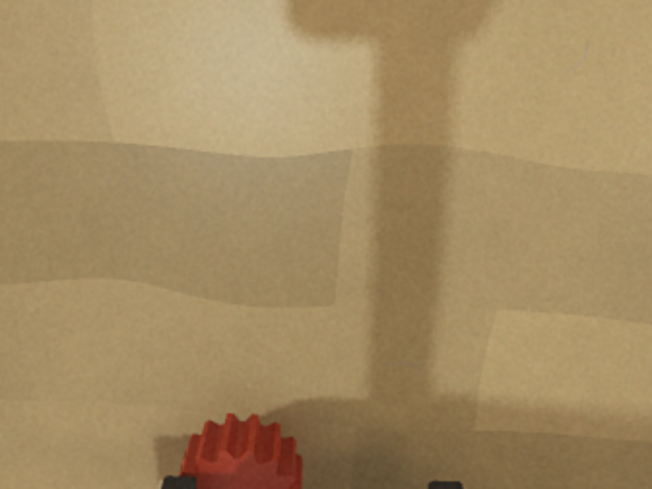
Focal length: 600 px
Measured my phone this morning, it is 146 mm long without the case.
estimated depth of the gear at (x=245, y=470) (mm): 157
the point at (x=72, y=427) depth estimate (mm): 170
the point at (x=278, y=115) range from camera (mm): 141
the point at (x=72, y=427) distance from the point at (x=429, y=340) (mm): 107
